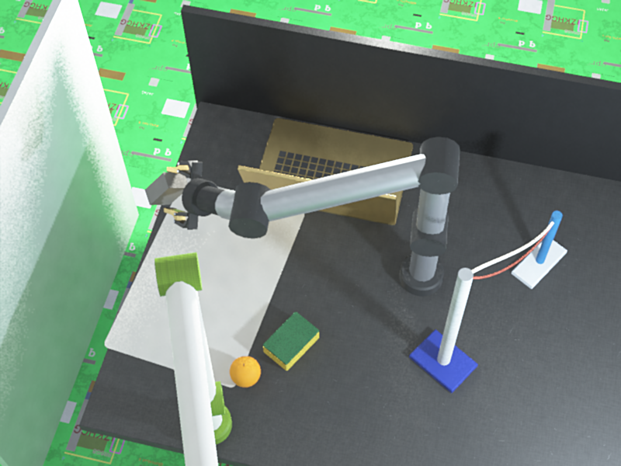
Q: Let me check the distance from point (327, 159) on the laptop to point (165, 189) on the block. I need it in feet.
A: 1.6 ft
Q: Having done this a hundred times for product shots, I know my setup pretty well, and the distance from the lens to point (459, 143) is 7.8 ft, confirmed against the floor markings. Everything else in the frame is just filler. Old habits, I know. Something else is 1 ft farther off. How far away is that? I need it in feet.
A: 8.8 ft
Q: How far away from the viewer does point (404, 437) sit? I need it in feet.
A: 6.7 ft
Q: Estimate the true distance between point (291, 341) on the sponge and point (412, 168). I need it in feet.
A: 1.6 ft
